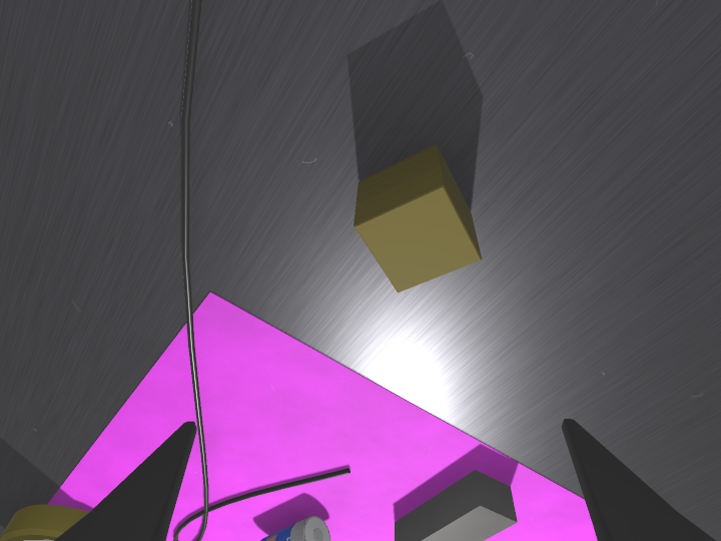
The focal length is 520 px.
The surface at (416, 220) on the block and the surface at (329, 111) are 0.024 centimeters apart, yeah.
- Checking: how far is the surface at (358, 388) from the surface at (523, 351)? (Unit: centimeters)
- ~8.8 centimeters
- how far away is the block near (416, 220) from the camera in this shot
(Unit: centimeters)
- ~17.9 centimeters
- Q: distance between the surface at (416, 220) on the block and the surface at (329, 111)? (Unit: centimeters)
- I think there's been a mix-up: it looks like 5.3 centimeters, not 0.024 centimeters.
